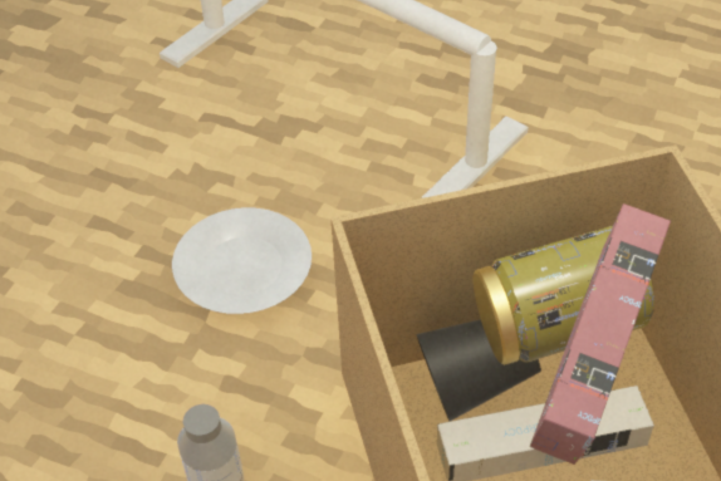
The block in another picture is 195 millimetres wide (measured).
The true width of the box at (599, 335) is 38 millimetres.
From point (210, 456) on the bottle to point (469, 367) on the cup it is 229 millimetres.
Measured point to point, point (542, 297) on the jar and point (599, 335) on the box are 111 millimetres apart.
